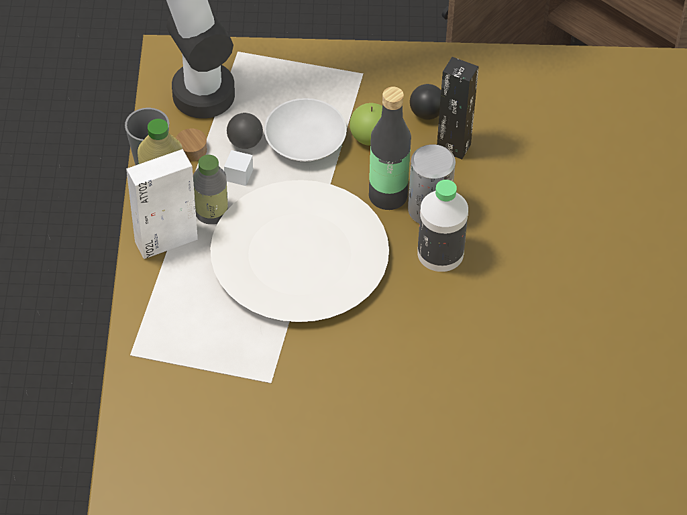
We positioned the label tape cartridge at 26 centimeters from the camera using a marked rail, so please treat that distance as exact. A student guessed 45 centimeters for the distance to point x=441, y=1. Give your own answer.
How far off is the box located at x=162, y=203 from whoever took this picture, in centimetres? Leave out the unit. 282
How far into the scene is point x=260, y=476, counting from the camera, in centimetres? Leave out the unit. 268
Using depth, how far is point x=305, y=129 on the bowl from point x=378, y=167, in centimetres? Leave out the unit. 21
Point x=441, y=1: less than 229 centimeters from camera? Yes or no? No
